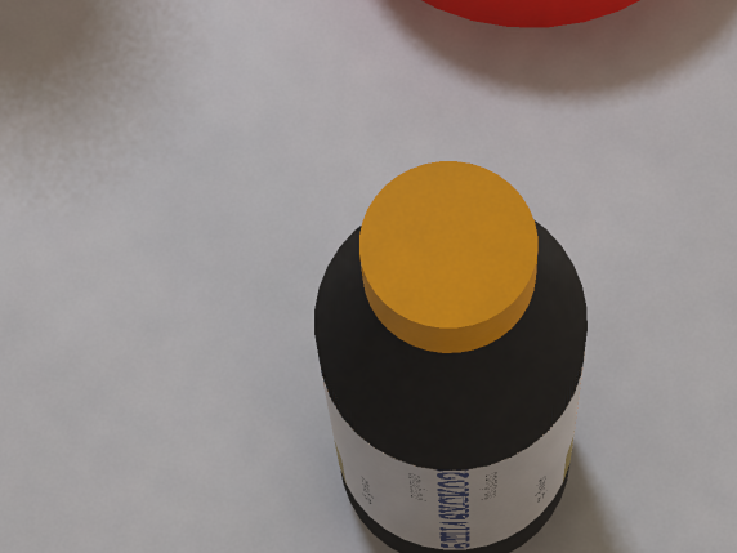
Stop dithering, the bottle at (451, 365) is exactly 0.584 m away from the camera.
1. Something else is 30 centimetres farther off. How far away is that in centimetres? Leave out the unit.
88.4
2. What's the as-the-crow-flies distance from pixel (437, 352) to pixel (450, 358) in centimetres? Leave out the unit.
0.4
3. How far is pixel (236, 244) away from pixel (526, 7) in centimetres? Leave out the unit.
11.6
